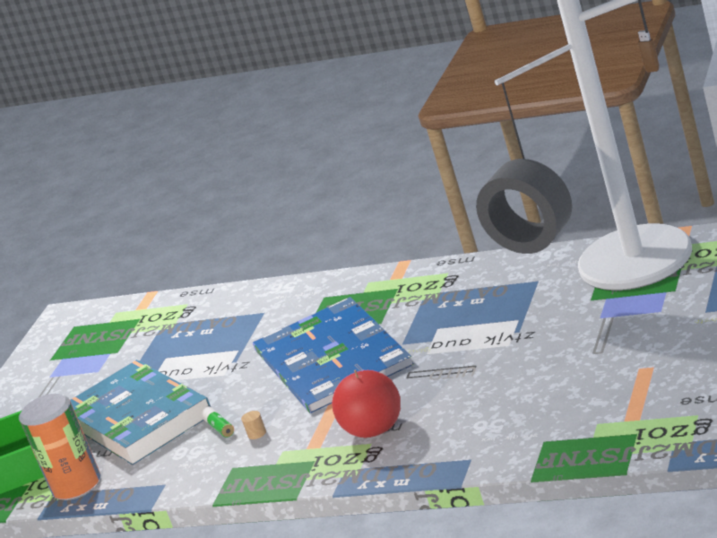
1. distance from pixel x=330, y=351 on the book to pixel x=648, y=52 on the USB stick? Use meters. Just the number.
0.57
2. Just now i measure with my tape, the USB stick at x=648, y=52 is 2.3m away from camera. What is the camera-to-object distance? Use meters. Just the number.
2.3
